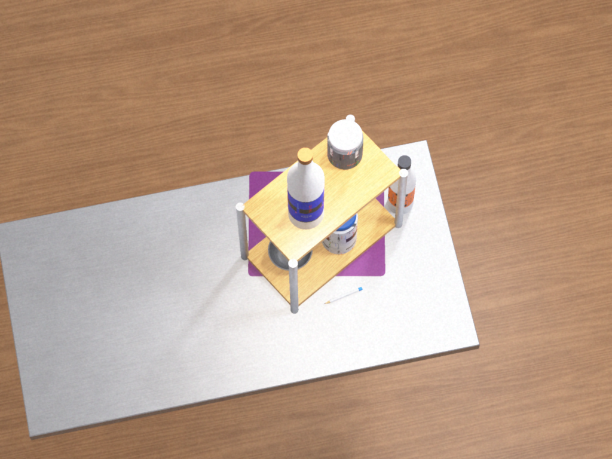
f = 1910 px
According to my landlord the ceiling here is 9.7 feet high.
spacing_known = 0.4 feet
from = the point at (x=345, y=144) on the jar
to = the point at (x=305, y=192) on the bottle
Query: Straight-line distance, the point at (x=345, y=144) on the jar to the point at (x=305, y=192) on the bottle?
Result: 0.4 feet.
